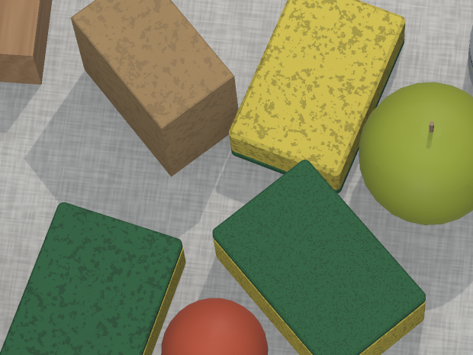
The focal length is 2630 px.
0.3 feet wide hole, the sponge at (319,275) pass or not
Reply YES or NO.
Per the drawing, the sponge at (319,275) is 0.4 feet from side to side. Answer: NO
